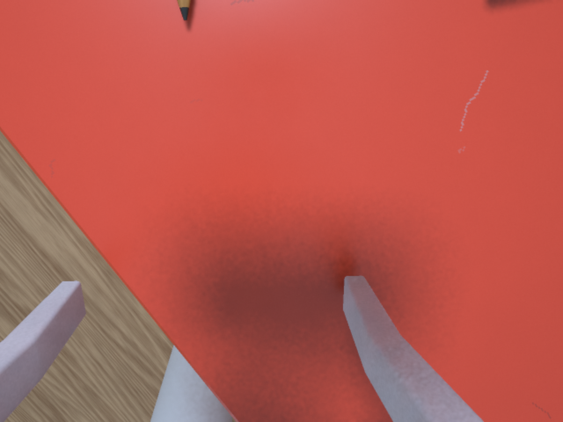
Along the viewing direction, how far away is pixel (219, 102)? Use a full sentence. Seen from the camera, pixel (219, 102) lies at a depth of 12.2 cm.
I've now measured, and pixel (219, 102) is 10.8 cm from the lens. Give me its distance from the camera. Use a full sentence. Seen from the camera, pixel (219, 102) lies at a depth of 10.8 cm.
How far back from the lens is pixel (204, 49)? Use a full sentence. The distance from the camera to pixel (204, 49) is 10.4 cm.
